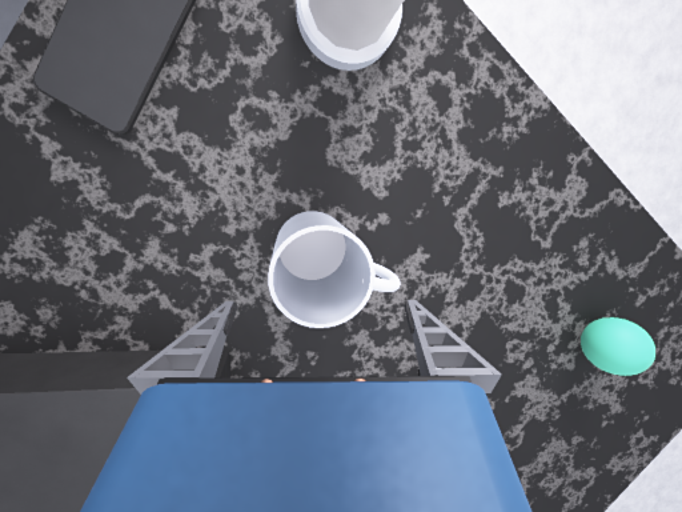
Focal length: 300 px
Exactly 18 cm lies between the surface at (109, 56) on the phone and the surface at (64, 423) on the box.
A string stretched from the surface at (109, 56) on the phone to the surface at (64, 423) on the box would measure 18 cm.
